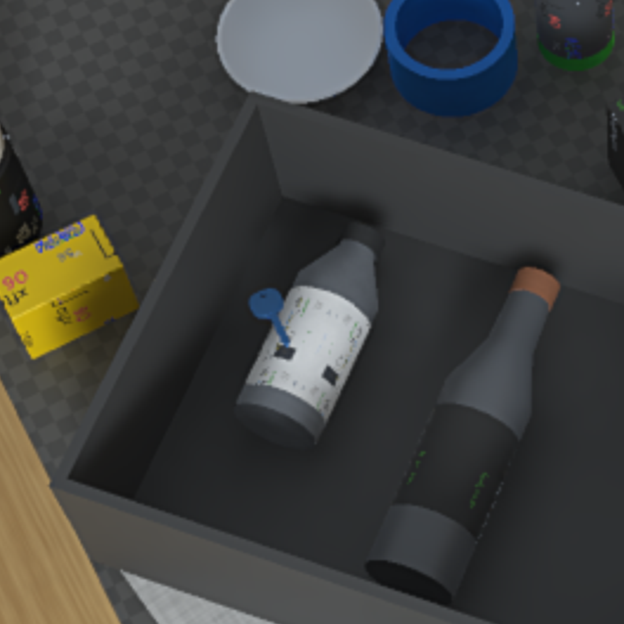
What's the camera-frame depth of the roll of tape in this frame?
about 1.67 metres
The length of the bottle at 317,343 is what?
about 0.16 metres
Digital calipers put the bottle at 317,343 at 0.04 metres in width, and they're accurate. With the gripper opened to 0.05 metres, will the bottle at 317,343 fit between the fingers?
yes
